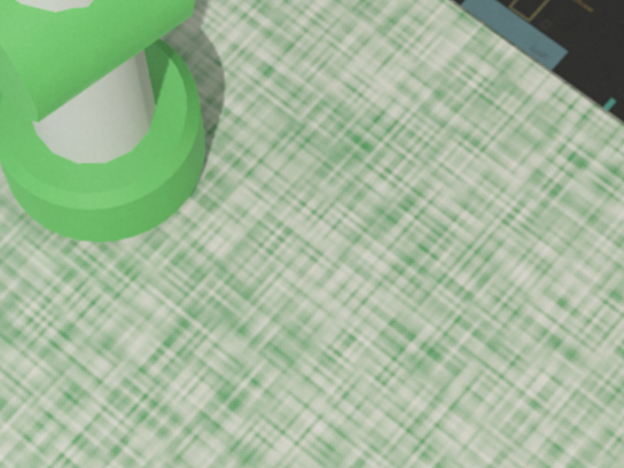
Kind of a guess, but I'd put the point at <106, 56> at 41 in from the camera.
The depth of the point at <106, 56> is 24.8 in.
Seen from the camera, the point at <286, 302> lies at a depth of 28.3 in.
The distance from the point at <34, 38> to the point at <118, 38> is 1.1 in.
